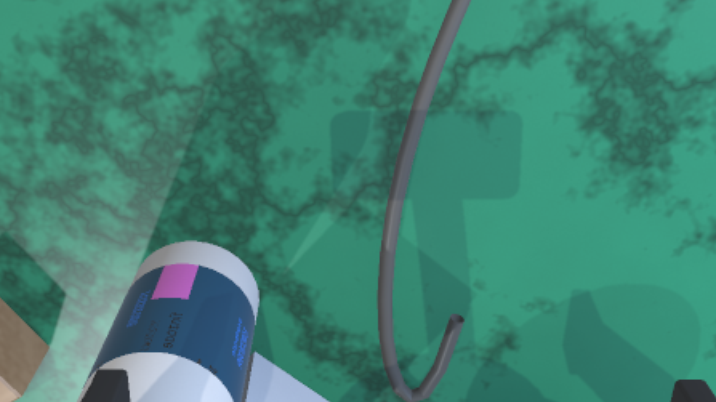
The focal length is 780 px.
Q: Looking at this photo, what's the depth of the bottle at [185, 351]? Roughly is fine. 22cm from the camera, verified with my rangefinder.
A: 22cm
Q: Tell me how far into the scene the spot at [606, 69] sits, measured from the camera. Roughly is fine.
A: approximately 25cm
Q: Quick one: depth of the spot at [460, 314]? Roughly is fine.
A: approximately 29cm
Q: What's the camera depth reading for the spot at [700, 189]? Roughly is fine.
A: approximately 27cm
